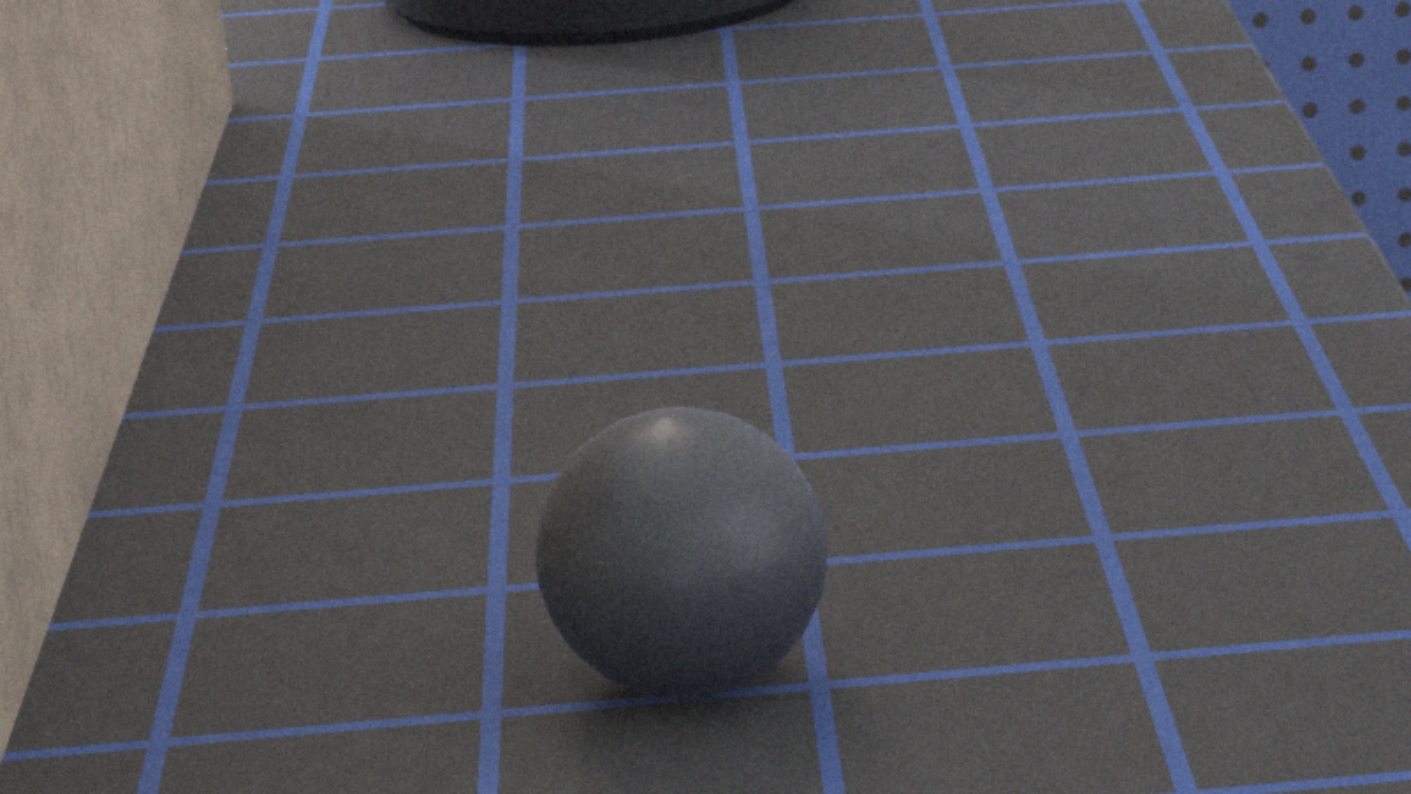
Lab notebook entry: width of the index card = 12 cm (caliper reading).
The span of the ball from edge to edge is 3.9 cm.
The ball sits 52.7 cm from the camera.
